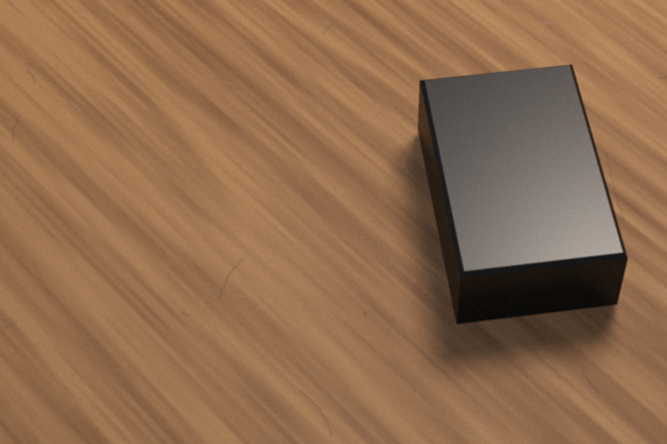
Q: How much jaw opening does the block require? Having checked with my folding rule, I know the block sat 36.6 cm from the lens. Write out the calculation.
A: Distance ≈ 36.6 cm, as given
Edge pixels: (434, 209), (603, 175)
Apparent size = √((603 − 434)² + (209 − 175)²) = 172 px
Focal length ≈ 1540 px
Real size = distance × apparent size / focal length = 36.6 × 172 / 1540 = 4.1 cm
